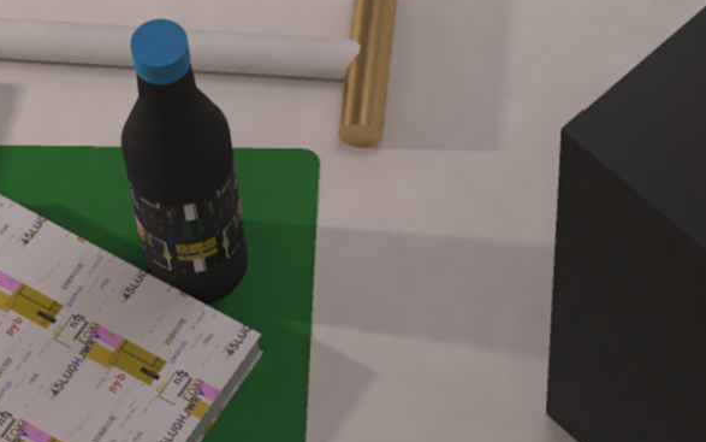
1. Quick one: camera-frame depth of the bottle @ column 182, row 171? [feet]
4.8 feet
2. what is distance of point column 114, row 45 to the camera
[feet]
5.4 feet
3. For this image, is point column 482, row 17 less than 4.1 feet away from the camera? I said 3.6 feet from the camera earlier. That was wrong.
no
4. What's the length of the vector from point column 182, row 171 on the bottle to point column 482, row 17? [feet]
1 foot
